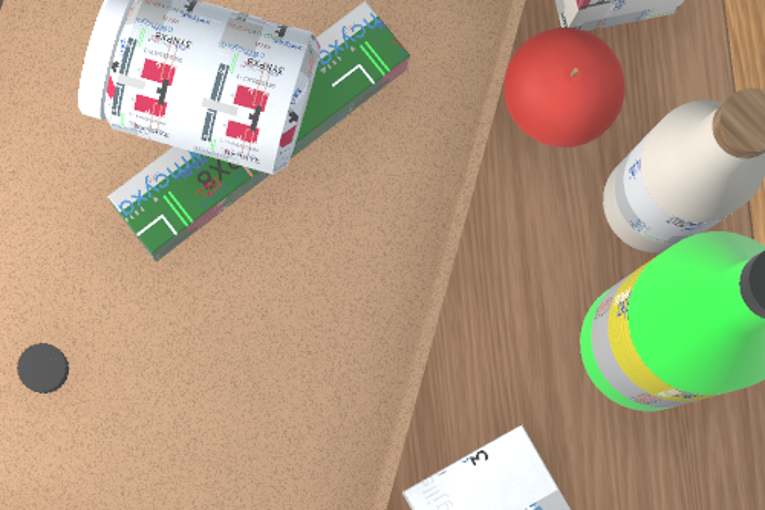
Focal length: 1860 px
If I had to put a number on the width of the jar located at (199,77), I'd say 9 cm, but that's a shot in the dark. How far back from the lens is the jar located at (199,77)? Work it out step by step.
True size ≈ 7.8 cm
Endpoints: (177, 146), (216, 6)
Size in the image = √((216 - 177)² + (146 - 6)²) = 145 px
Distance = focal length × true size / size in the image = 1860 × 7.8 / 145 = 100.1 cm
